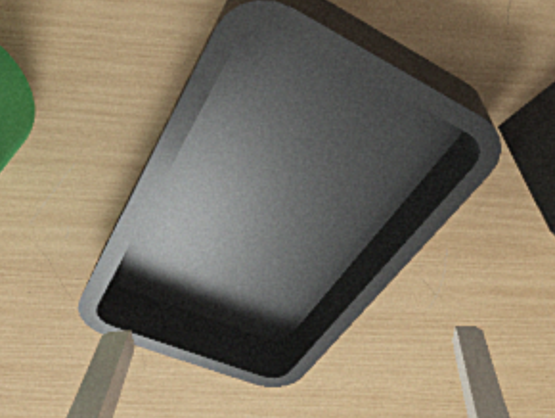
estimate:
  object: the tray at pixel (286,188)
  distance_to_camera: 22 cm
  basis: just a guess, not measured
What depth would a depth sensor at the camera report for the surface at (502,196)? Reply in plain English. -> Relative to the camera, the surface at (502,196) sits at a depth of 17.6 cm.
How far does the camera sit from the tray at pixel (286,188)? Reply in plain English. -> The distance between the lens and the tray at pixel (286,188) is 17.5 cm.
